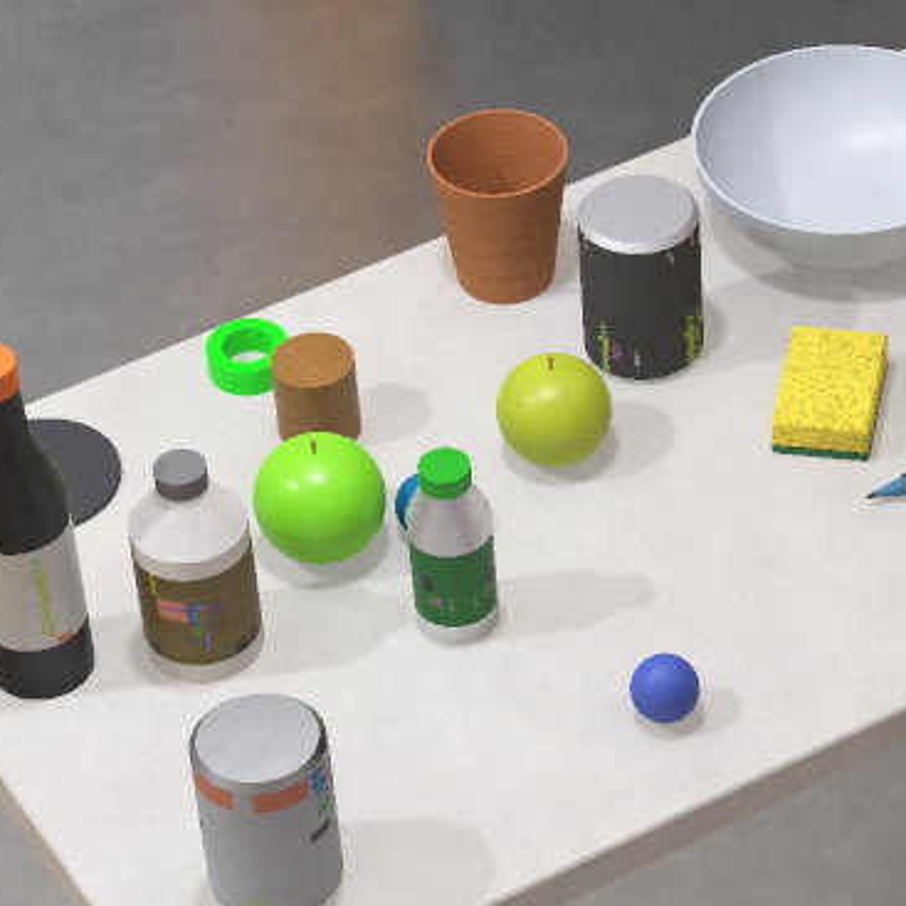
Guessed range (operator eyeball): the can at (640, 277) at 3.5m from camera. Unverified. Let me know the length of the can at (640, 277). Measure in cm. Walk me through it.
Distance ≈ 265.2 cm
Edges: (637, 176), (643, 380)
Size in pixels = √((643 − 637)² + (380 − 176)²) = 204 px
Focal length ≈ 4350 px
True size = distance × size in pixels ÷ focal length = 265.2 × 204 ÷ 4350 = 12.4 cm
